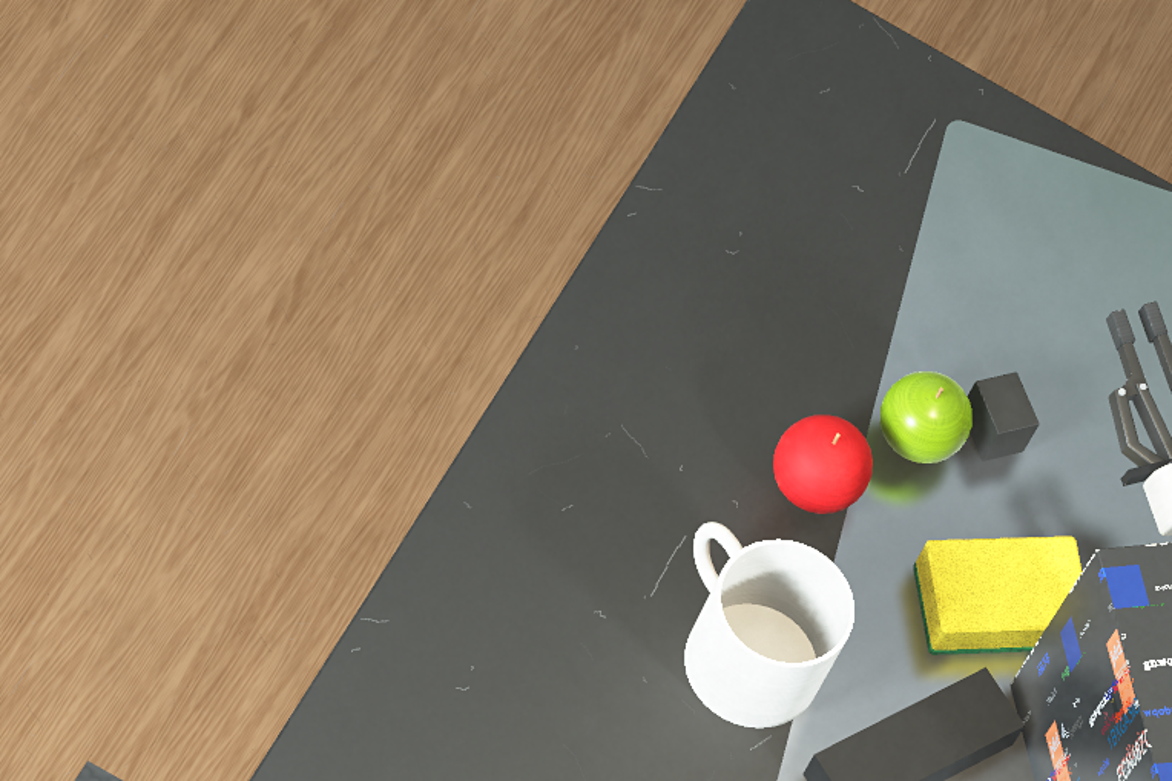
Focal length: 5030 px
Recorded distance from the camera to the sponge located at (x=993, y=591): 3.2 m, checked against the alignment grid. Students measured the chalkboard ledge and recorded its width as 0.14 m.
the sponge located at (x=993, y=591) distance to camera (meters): 3.2
